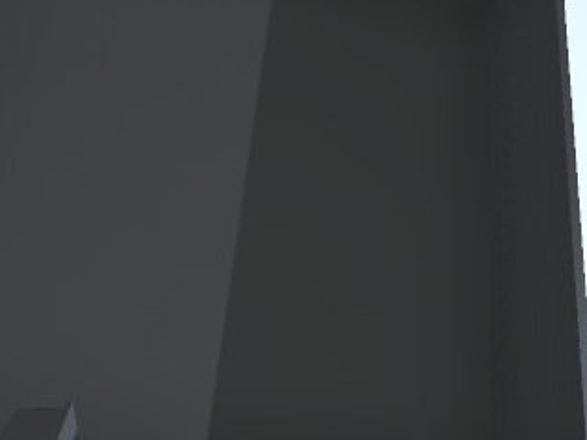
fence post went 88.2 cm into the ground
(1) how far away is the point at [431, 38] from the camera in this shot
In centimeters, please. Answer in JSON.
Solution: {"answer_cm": 37.5}
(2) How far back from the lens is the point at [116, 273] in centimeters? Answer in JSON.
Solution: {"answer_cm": 28.9}
